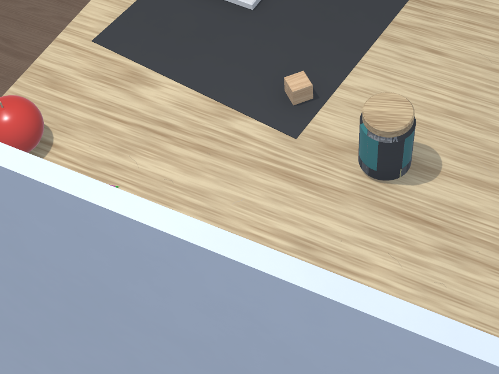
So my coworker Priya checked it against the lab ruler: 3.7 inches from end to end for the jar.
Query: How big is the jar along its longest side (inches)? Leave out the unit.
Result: 3.7
